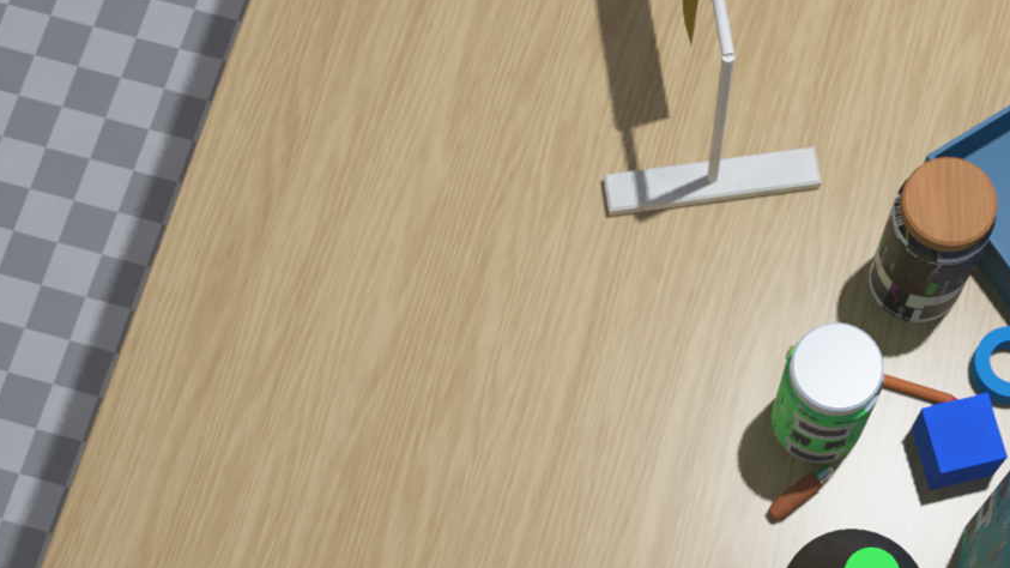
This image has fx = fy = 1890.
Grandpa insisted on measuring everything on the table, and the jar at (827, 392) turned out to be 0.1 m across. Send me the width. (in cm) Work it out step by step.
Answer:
Physical size = 10.0 cm (given)
So the width is 10.0 cm.
